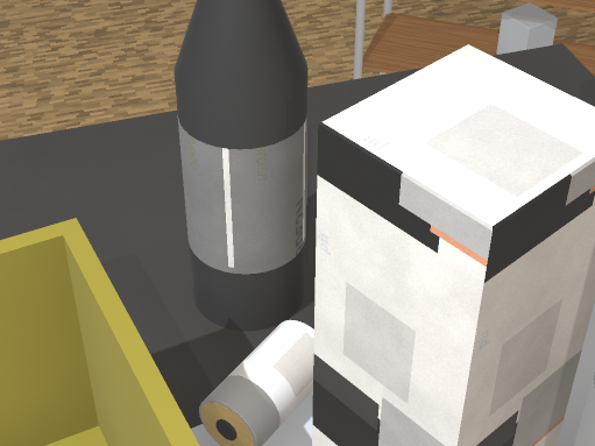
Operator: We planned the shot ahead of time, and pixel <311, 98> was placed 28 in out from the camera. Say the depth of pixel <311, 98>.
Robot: 28 in.
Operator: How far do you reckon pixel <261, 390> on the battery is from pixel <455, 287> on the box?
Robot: About 6.6 in.
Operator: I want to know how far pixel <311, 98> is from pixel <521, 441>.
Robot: About 14 in.
